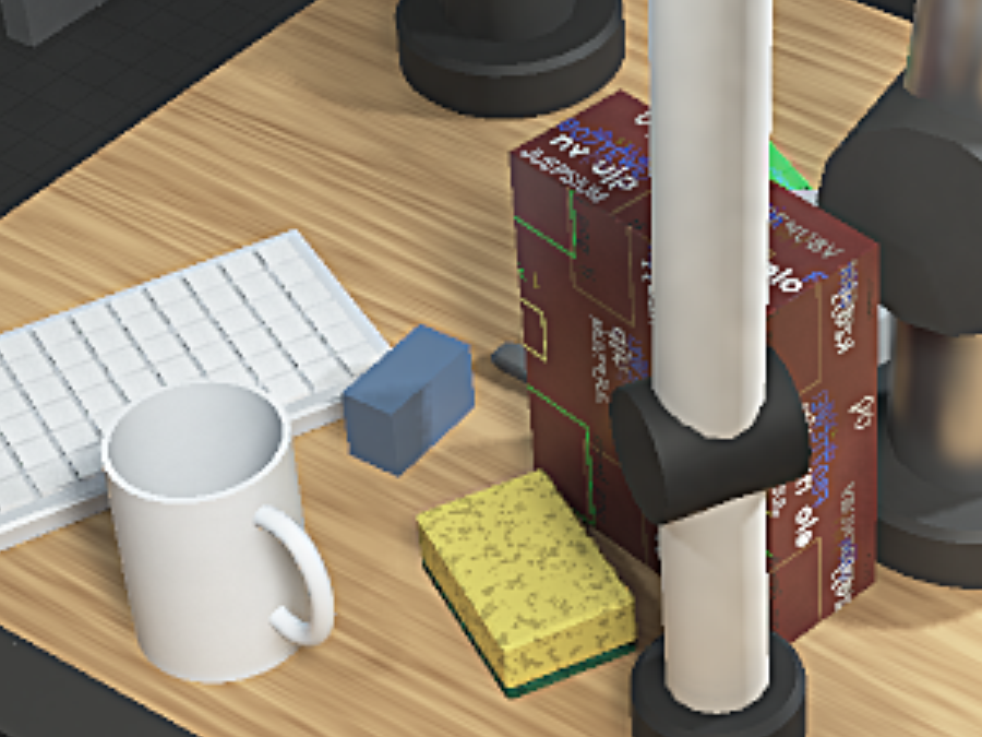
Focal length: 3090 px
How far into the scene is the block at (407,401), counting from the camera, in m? 1.39m
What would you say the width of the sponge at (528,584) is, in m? 0.07m
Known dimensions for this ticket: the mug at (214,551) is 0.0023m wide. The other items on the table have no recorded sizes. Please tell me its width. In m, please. It looks closer to 0.07m, so I'd double-check that 0.0023m.
